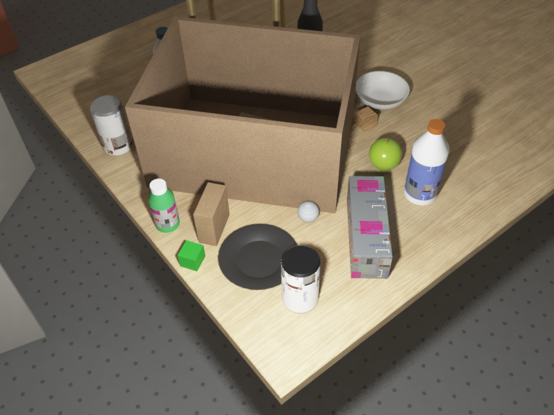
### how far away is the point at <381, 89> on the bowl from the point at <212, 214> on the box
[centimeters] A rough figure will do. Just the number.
59

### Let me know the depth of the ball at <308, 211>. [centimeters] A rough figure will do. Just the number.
119

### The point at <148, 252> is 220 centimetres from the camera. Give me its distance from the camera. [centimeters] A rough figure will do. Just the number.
220

